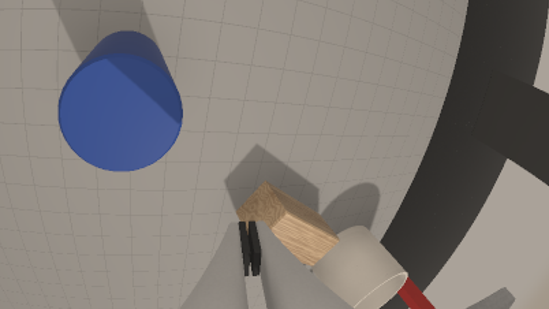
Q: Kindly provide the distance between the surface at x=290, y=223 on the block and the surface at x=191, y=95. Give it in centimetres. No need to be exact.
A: 12cm
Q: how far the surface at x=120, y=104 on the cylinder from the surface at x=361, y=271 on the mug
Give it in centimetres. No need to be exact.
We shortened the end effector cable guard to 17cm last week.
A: 30cm
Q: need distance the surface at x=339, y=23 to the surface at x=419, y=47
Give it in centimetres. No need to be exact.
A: 11cm
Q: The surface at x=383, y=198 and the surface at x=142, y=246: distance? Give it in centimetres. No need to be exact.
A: 28cm
